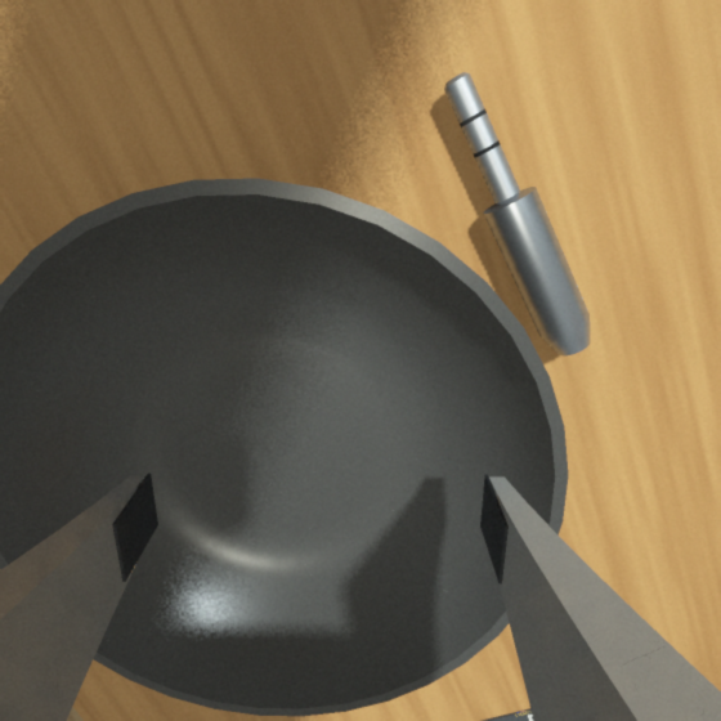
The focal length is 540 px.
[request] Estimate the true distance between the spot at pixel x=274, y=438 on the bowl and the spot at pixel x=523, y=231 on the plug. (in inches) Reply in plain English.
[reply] Straight-line distance, the spot at pixel x=274, y=438 on the bowl to the spot at pixel x=523, y=231 on the plug: 3.4 inches.
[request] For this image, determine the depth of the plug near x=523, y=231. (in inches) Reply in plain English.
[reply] The scene depth at the plug near x=523, y=231 is 4.9 inches.
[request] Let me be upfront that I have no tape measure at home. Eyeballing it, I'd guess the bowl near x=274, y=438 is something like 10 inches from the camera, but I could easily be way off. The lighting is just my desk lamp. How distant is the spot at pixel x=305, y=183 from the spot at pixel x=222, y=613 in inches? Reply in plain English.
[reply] The distance from the spot at pixel x=222, y=613 to the spot at pixel x=305, y=183 is 5 inches.
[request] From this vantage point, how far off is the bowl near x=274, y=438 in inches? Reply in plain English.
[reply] The bowl near x=274, y=438 is at a depth of 6.2 inches.
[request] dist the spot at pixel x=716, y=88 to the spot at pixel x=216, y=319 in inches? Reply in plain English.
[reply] Measured point to point, the spot at pixel x=716, y=88 and the spot at pixel x=216, y=319 are 5.3 inches apart.
